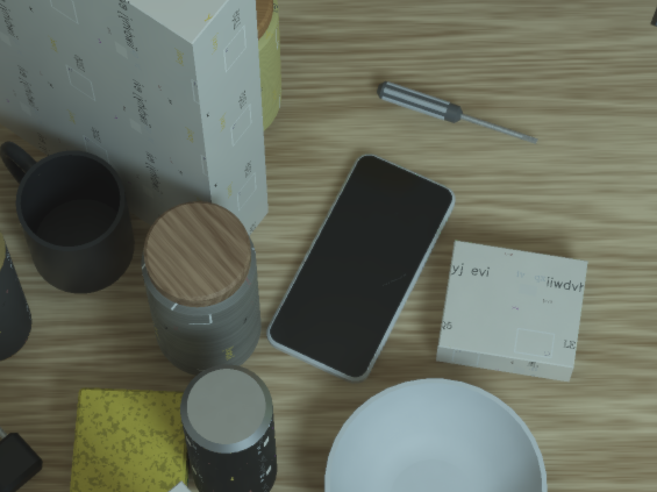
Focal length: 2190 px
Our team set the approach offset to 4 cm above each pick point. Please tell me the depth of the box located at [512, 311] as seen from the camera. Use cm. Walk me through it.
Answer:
True span ≈ 8.5 cm
Endpoints: (446, 300), (579, 321)
Apparent span = √((579 − 446)² + (321 − 300)²) = 135 px
Depth = focal length × true span ÷ apparent span = 2190 × 8.5 ÷ 135 = 137.9 cm
